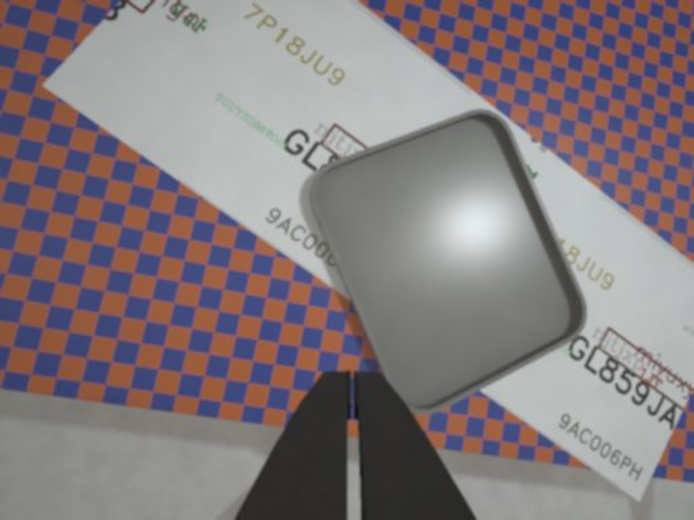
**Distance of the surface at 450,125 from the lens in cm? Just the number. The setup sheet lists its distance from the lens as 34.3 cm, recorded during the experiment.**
34.3

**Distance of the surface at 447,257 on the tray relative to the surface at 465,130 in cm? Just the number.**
12.1

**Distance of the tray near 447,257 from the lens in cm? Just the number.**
33.4

